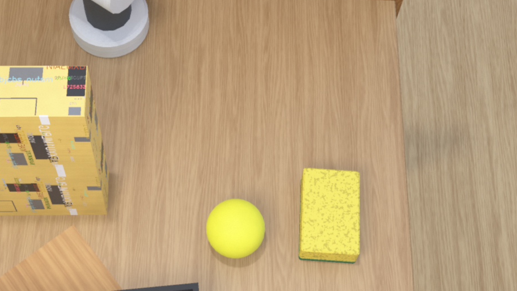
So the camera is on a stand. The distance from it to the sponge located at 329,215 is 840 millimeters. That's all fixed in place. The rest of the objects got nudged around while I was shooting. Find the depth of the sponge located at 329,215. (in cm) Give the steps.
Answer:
Depth = 84.0 cm (from the question)
No estimate is needed, so the answer is 84.0 cm.
